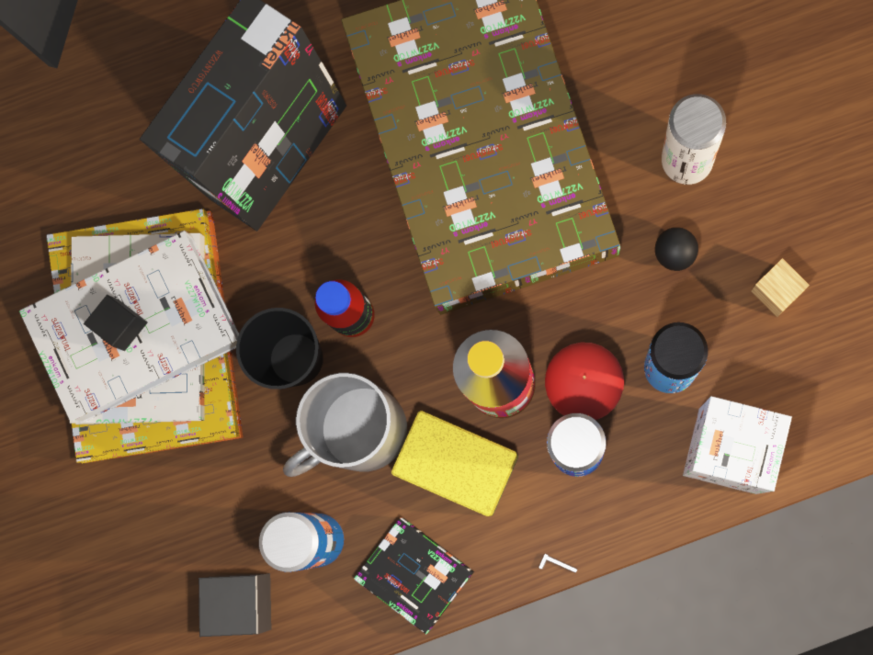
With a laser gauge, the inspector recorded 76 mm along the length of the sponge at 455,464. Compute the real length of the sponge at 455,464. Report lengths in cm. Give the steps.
True size = 7.6 cm (from the question)
So the length is 7.6 cm.
